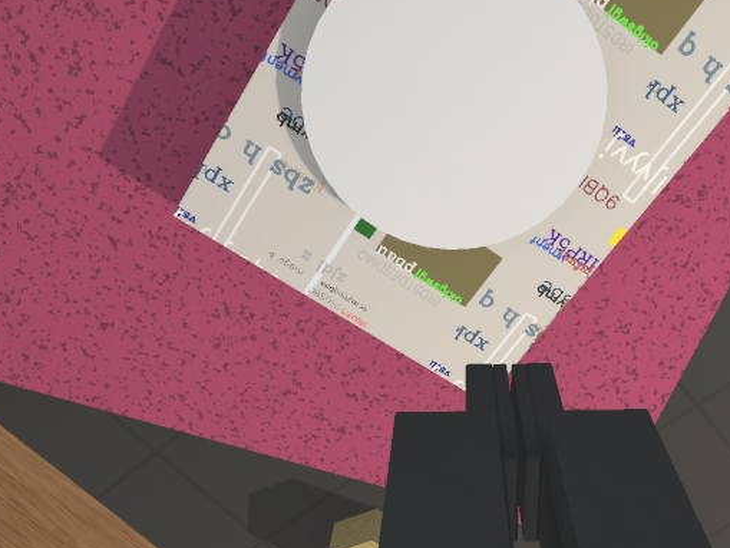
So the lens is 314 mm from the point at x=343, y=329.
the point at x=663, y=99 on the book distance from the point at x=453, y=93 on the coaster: 79 mm
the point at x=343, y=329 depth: 314 mm
